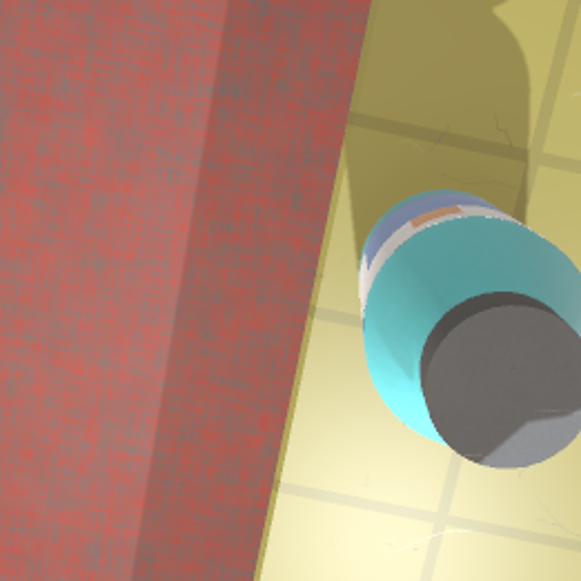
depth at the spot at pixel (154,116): 43.1 inches.
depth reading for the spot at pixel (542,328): 6.4 inches.
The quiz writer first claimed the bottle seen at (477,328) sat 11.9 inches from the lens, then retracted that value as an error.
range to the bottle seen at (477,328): 6.4 inches.
